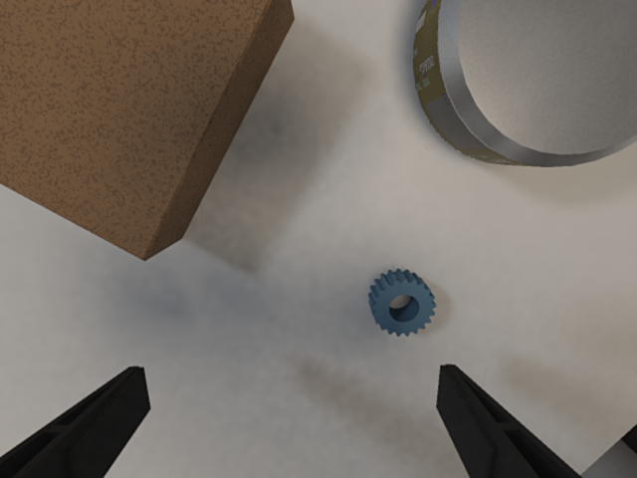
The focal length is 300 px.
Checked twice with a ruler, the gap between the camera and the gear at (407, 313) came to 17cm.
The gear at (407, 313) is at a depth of 17cm.
